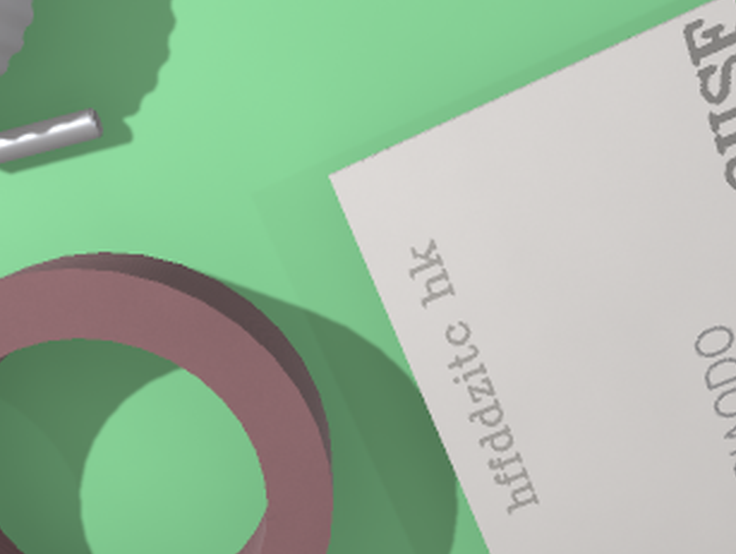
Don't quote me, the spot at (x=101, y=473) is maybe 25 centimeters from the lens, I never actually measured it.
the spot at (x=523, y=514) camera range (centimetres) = 18.2
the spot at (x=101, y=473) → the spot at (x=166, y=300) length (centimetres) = 6
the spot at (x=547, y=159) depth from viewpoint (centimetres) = 16.8
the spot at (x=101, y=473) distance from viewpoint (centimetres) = 18.4
